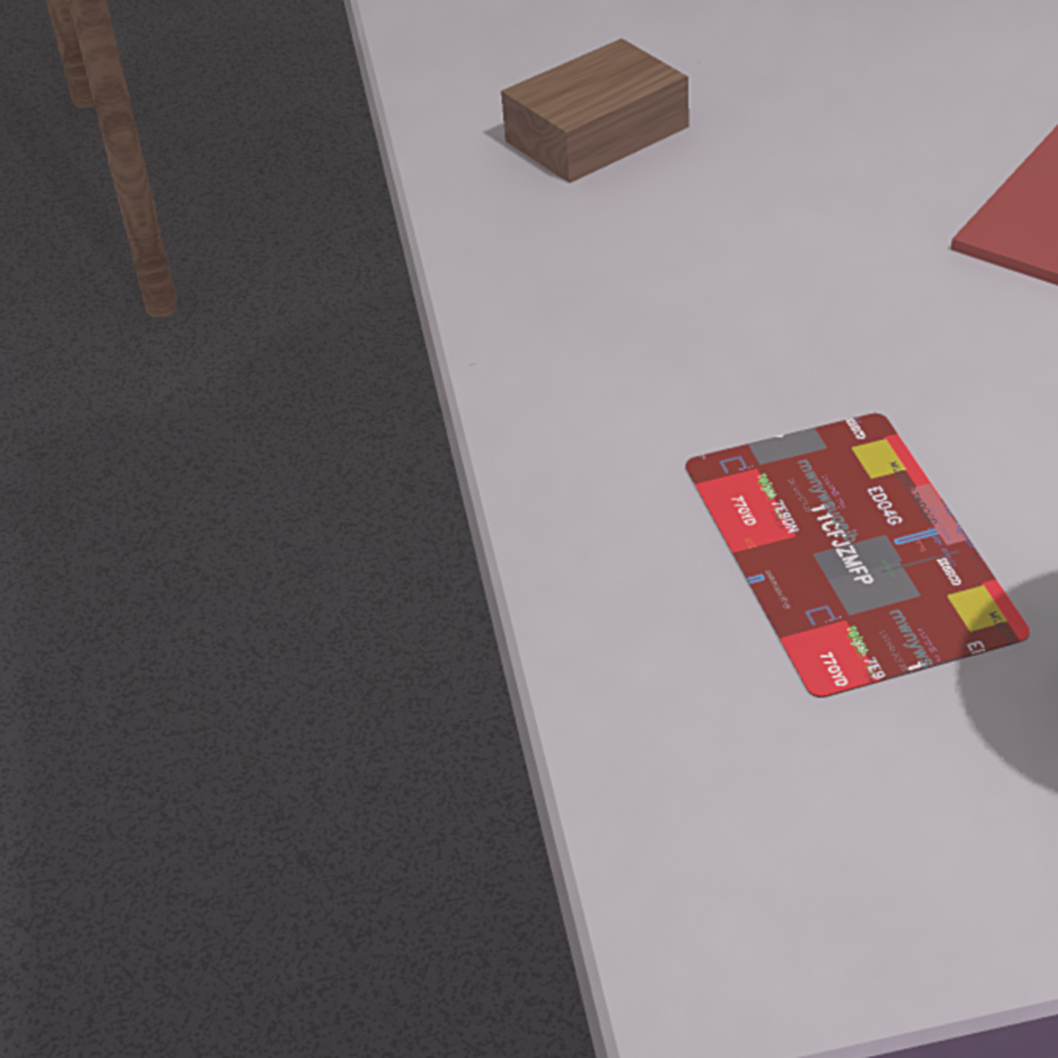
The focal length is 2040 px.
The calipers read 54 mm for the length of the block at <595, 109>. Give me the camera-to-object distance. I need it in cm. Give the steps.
Real size = 5.4 cm (from the question)
Edge pixels: (514, 146), (679, 72)
Apparent size = √((679 − 514)² + (146 − 72)²) = 181 px
Distance from the camera = focal length × real size / apparent size = 2040 × 5.4 / 181 = 60.9 cm
